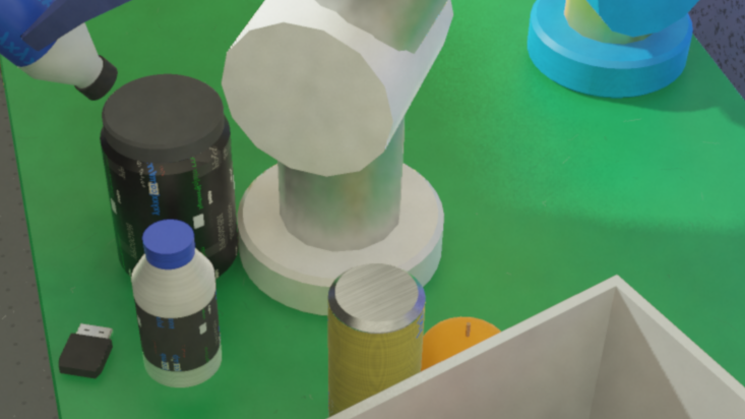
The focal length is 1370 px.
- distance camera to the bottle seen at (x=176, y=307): 822 mm.
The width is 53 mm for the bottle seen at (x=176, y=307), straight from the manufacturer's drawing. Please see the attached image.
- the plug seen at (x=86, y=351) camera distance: 955 mm.
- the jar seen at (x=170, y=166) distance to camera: 923 mm.
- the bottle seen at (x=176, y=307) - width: 53 mm.
